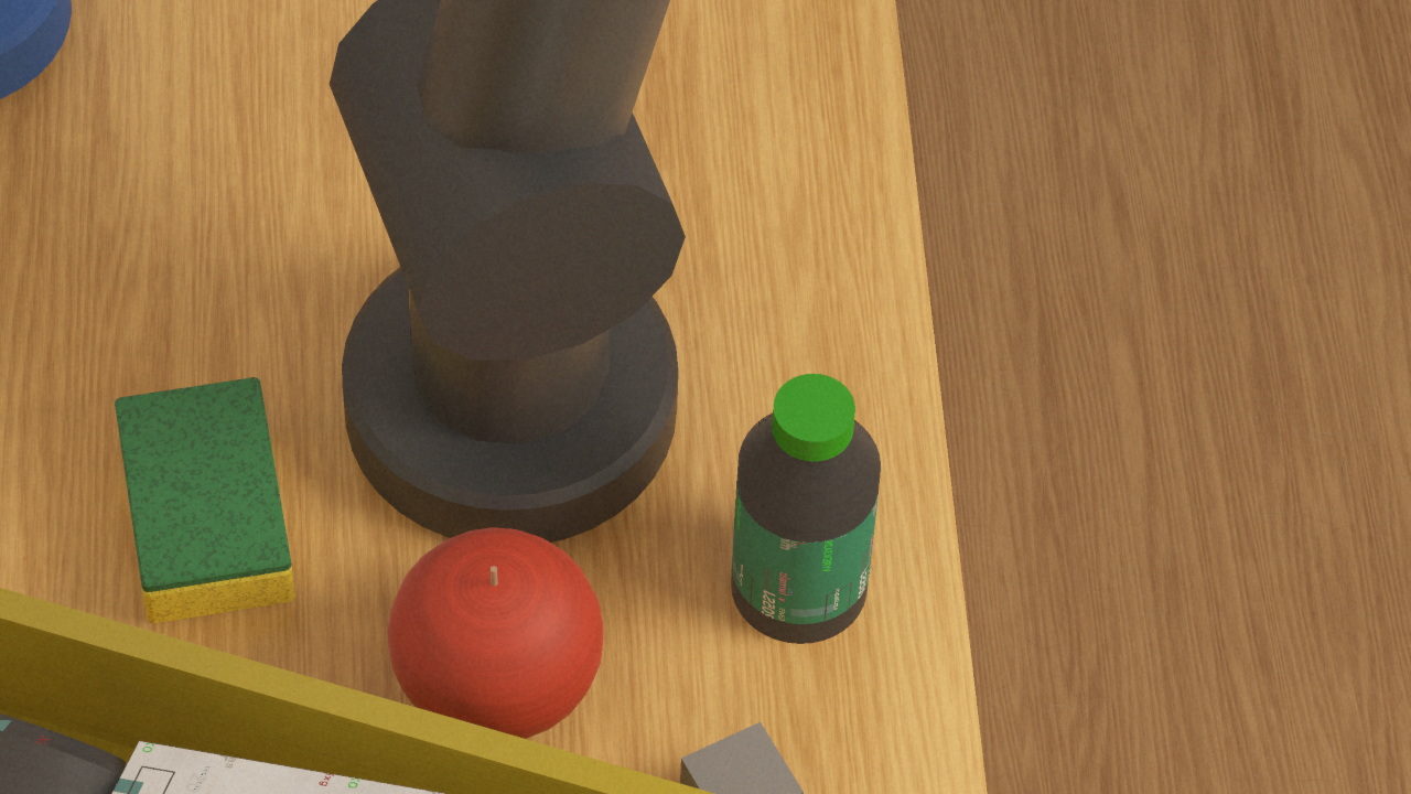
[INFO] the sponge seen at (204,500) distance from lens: 1.58 m
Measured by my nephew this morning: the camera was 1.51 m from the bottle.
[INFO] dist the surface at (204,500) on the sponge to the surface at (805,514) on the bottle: 0.24 m
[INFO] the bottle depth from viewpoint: 1.51 m
